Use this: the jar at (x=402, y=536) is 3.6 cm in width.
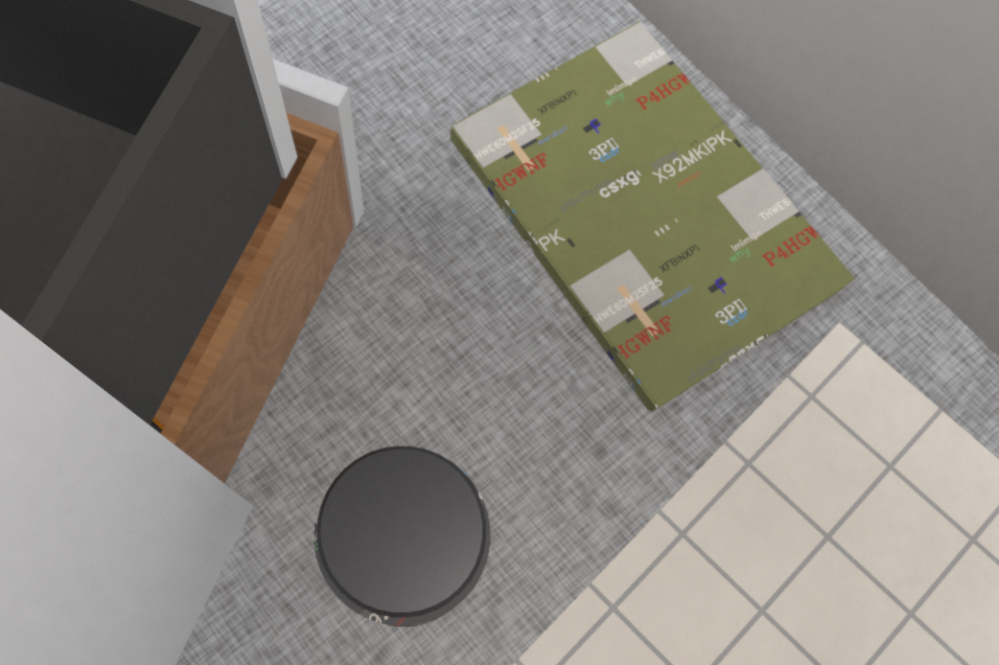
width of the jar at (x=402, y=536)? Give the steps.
Real span ≈ 3.6 cm (given)
Answer: 3.6 cm
